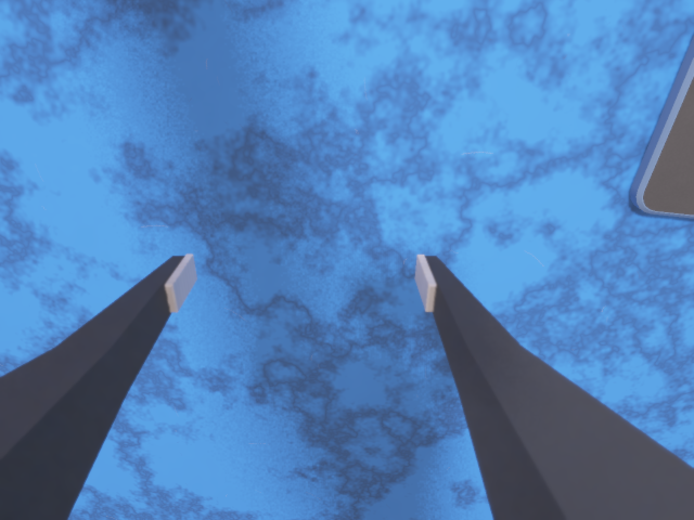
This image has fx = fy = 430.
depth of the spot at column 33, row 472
7 cm
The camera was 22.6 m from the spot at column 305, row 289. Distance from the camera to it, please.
That 22.6 m doesn't fit this picture. I'd estimate 22.6 cm.
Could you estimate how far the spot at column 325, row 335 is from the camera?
23.9 cm
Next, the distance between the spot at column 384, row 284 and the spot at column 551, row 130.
10.4 cm
